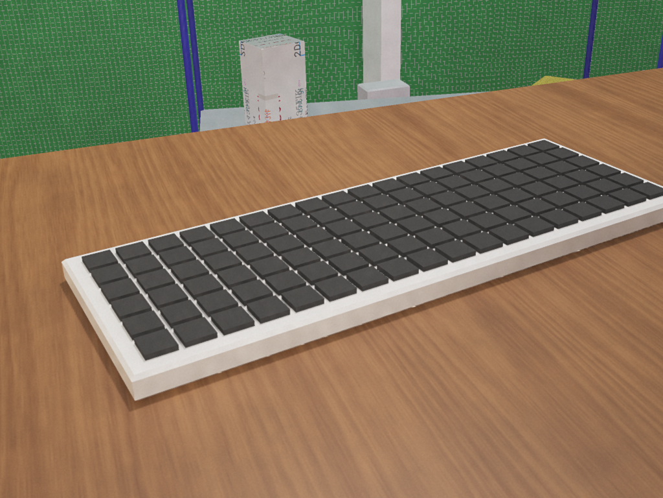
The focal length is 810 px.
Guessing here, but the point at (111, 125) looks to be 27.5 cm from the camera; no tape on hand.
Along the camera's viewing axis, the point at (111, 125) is 257.7 cm out.
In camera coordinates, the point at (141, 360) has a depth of 36.2 cm.
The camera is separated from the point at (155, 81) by 253.1 cm.
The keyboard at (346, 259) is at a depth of 43.5 cm.
